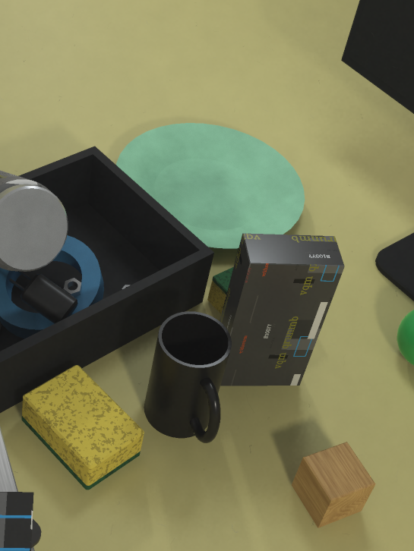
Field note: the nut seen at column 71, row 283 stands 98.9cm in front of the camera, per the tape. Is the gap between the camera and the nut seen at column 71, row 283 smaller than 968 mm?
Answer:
No
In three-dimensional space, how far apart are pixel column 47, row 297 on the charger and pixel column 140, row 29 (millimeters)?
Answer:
~651 mm
